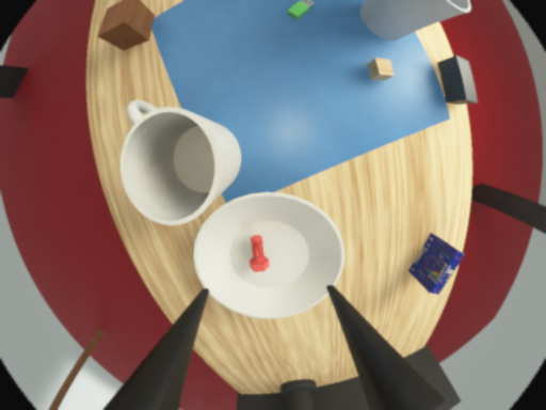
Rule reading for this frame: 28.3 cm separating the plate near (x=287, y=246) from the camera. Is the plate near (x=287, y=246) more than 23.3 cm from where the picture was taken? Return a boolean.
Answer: True
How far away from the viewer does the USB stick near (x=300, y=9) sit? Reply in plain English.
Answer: In camera coordinates, the USB stick near (x=300, y=9) has a depth of 17.5 cm.
